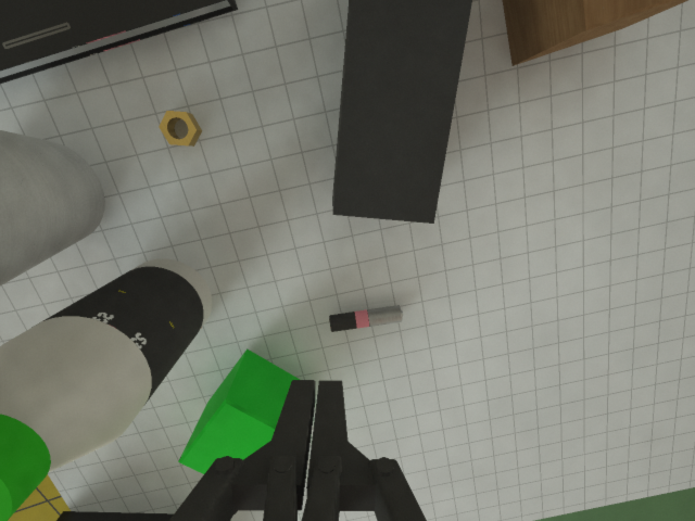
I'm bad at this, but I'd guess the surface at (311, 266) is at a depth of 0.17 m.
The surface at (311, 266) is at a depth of 0.206 m.
